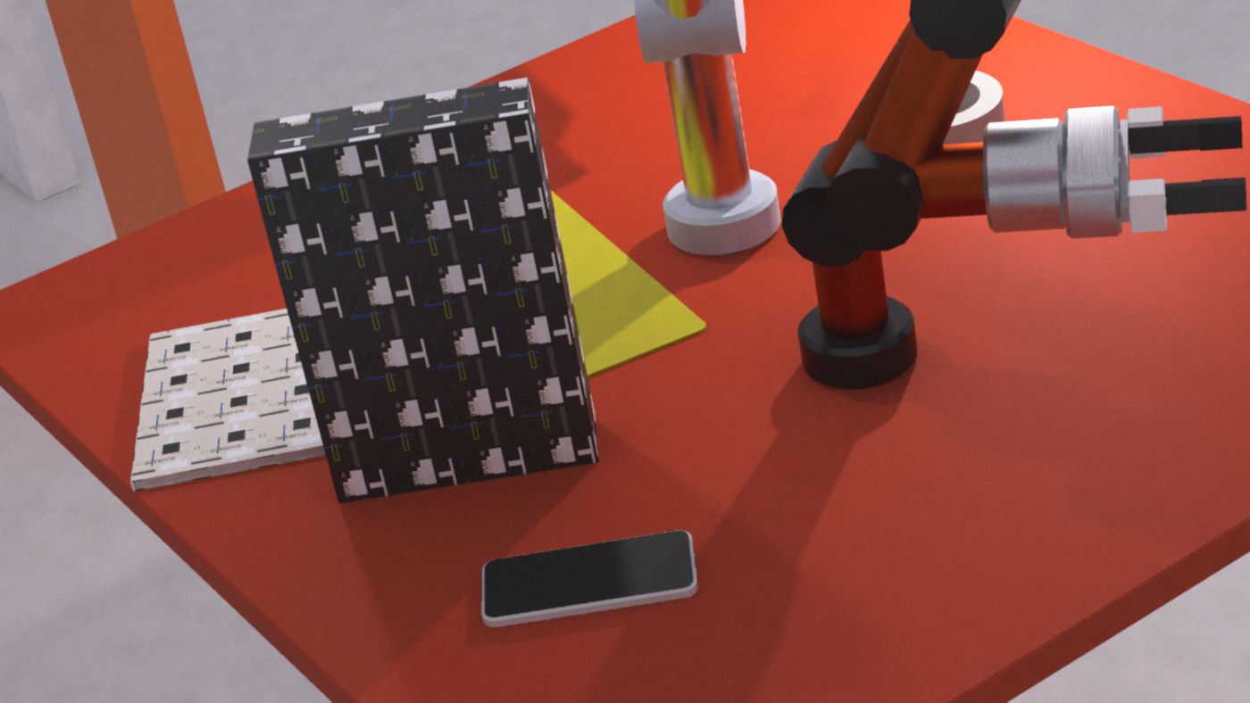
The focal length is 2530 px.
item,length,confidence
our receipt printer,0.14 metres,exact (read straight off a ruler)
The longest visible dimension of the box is 0.29 metres.
